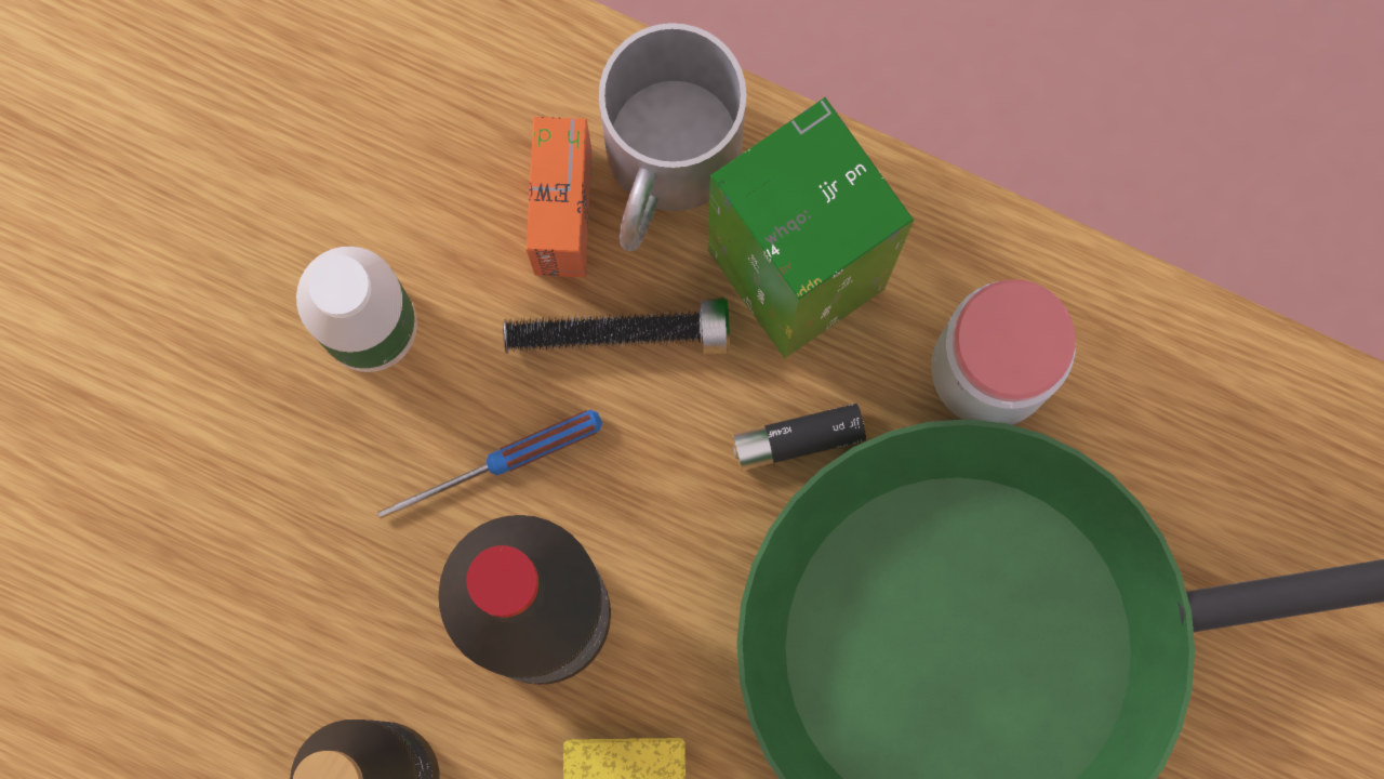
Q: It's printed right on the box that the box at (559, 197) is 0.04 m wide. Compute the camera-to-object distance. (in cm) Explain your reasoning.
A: Real size ≈ 4.0 cm (from the question)
Endpoints: (529, 195), (588, 198)
Apparent size = √((588 - 529)² + (198 - 195)²) = 59 px
Focal length ≈ 2670 px
Distance = focal length × real size / apparent size = 2670 × 4.0 / 59 = 181.0 cm
